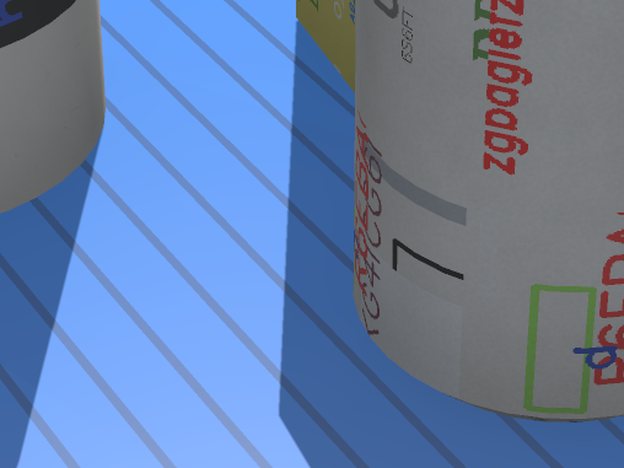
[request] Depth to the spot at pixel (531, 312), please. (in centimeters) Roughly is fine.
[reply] 44 cm
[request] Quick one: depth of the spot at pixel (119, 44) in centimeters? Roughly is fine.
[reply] 57 cm
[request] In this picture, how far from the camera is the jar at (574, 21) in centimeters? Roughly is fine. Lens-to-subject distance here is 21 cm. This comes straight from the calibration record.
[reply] 21 cm
